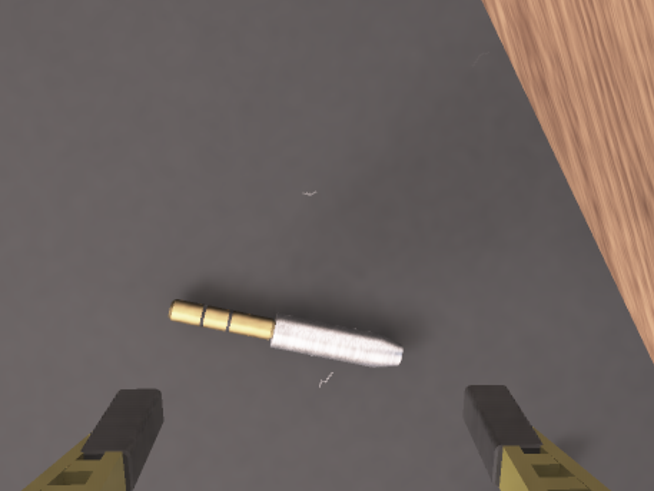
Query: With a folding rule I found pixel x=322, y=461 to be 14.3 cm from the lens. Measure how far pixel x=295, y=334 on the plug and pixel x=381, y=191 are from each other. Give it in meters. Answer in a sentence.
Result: The vector from pixel x=295, y=334 on the plug to pixel x=381, y=191 has a length of 0.037 meters.
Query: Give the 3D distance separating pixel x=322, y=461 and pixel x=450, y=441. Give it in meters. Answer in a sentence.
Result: Going straight from pixel x=322, y=461 to pixel x=450, y=441 covers 0.032 meters.
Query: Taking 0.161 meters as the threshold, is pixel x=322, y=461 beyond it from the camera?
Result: Nope.
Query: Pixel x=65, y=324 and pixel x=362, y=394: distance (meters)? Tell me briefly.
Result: Straight-line distance, pixel x=65, y=324 to pixel x=362, y=394: 0.07 meters.
